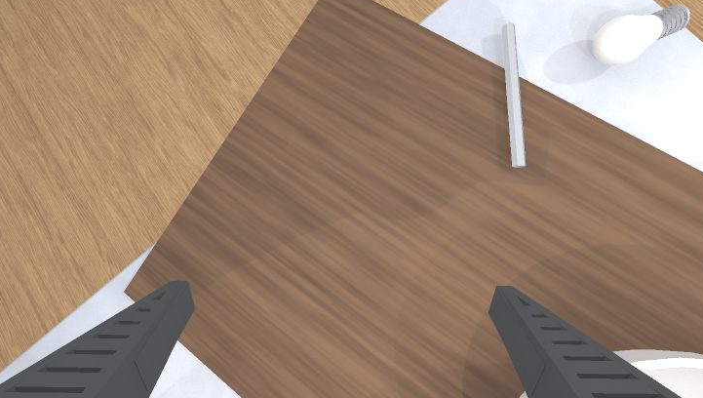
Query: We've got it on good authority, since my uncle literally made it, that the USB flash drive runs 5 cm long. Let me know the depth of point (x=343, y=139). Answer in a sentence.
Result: The camera depth at point (x=343, y=139) is 19.7 cm.
